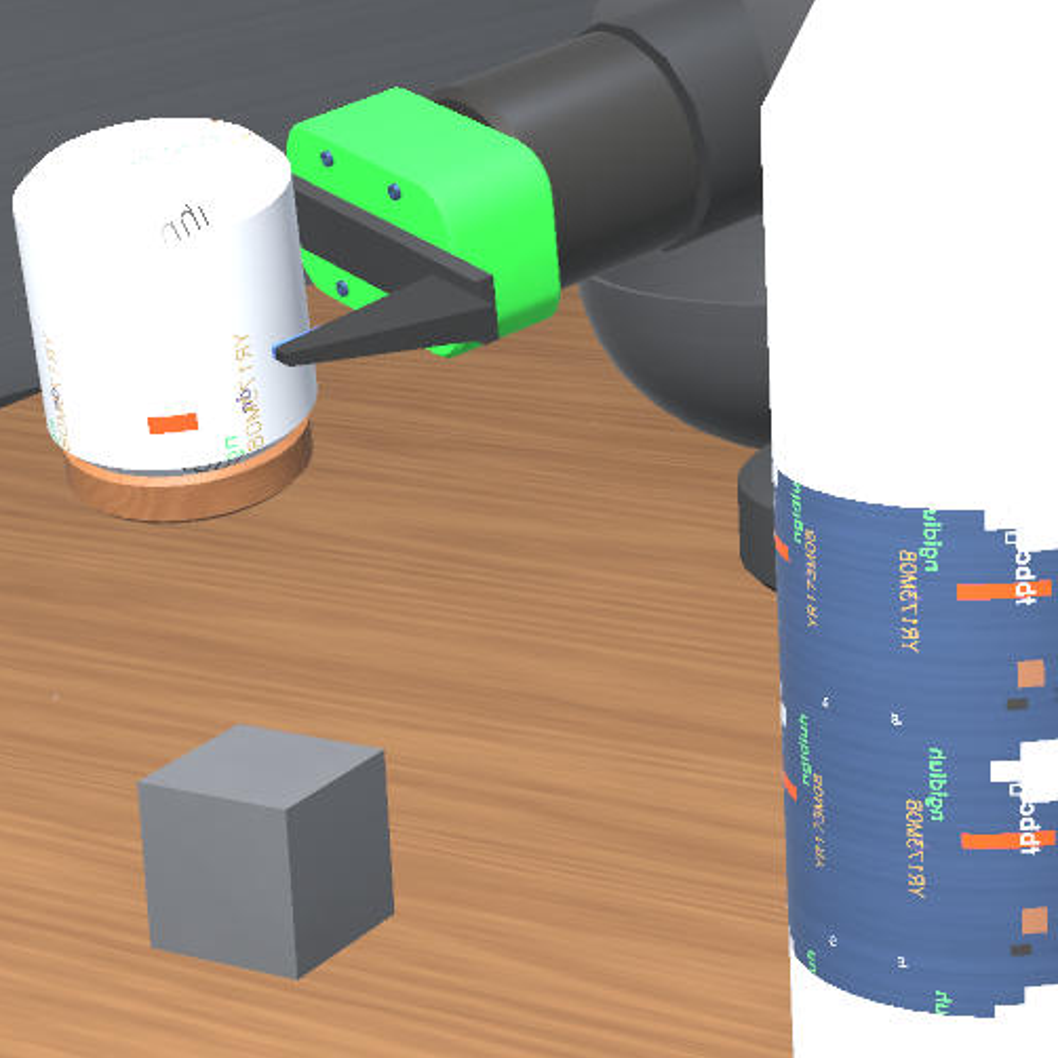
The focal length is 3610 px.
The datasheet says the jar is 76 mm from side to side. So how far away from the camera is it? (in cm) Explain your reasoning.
Physical span = 7.6 cm (from the question)
Edges: (33, 340), (307, 301)
Span in pixels = √((307 − 33)² + (340 − 301)²) = 277 px
Distance from the camera = focal length × physical span ÷ span in pixels = 3610 × 7.6 ÷ 277 = 99.0 cm
